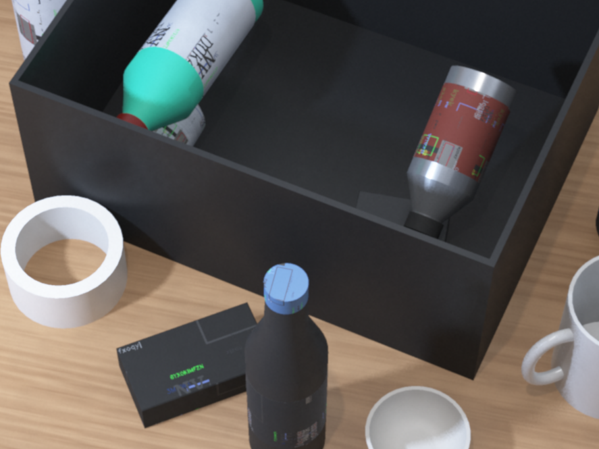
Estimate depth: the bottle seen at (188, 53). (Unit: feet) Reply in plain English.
The bottle seen at (188, 53) is at a depth of 4.6 feet.
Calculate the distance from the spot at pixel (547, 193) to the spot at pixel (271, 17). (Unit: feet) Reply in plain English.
The Euclidean distance from the spot at pixel (547, 193) to the spot at pixel (271, 17) measures 1.1 feet.
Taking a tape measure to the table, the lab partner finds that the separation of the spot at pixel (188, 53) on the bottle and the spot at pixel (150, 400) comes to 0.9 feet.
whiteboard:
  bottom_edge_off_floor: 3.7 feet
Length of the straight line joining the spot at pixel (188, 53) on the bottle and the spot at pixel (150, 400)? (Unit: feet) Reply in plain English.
The direct distance between the spot at pixel (188, 53) on the bottle and the spot at pixel (150, 400) works out to 0.9 feet.
